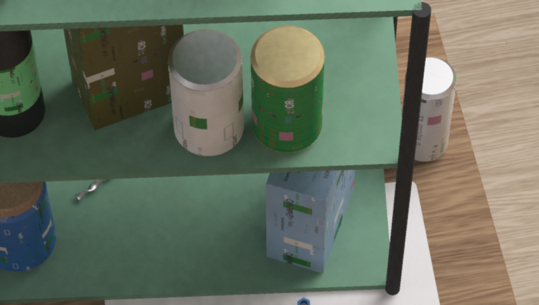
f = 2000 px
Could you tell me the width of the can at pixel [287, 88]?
0.06 m
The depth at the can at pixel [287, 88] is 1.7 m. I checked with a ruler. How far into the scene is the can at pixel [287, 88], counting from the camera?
1.7 m
